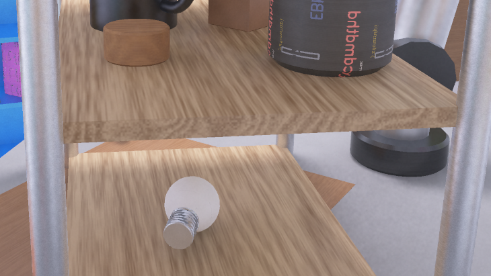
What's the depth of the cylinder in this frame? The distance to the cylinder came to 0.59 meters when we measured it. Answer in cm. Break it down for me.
Depth: about 59.0 cm (given)
Answer: 59.0 cm
